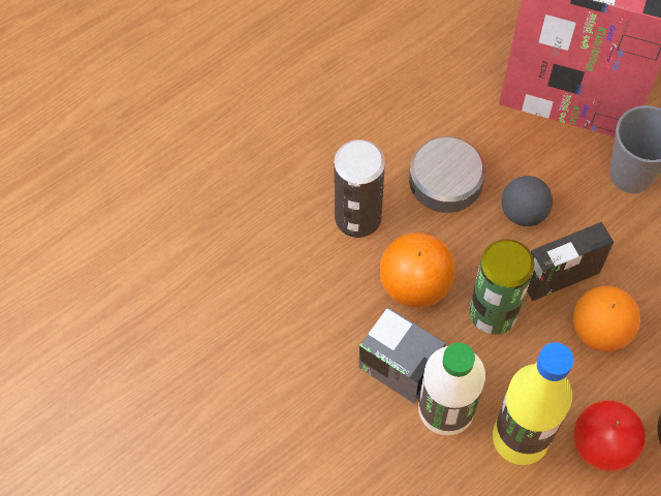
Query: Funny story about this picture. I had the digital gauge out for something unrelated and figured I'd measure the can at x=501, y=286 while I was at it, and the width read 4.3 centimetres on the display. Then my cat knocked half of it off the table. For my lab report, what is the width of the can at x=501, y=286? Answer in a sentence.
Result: The stated value is 4.3 centimetres.
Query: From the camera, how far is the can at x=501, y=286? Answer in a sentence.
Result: The depth is 99.9 centimetres.
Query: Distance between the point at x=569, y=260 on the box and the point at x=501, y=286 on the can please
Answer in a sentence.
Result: It comes to 8.9 centimetres.
